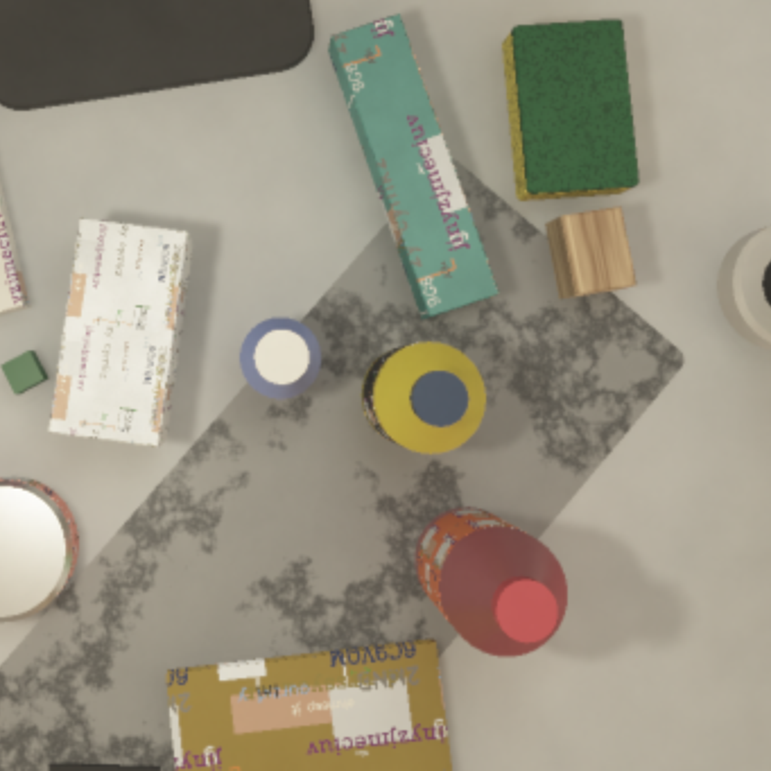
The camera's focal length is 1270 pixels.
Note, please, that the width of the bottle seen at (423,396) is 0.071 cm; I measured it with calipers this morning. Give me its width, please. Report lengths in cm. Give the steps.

0.071 cm can't be right, so I'll go by the picture.
Depth ≈ 72.2 cm
Edges: (362, 397), (484, 397)
Apparent span = 484 − 362 = 122 px
Real span = depth × apparent span ÷ focal length = 72.2 × 122 ÷ 1270 = 6.9 cm
